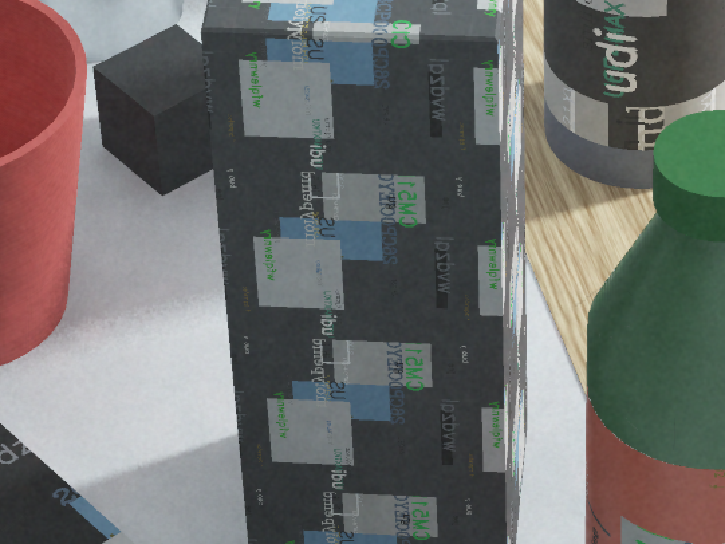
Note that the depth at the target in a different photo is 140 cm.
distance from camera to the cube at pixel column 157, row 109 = 98.6 cm
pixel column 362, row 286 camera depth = 79.5 cm
